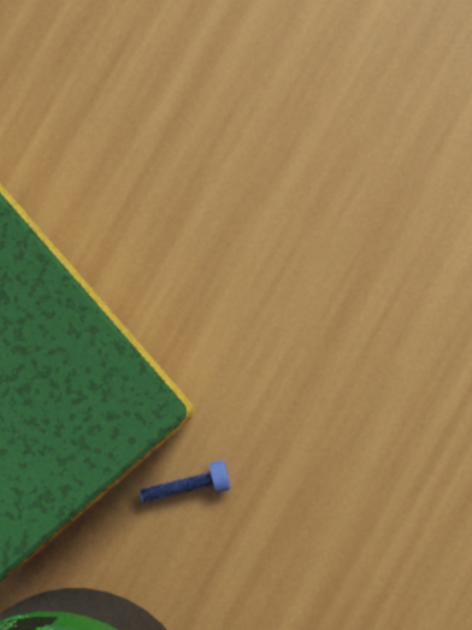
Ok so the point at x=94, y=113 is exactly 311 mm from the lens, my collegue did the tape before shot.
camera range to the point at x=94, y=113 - 311 mm
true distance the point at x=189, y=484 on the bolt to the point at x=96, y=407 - 33 mm
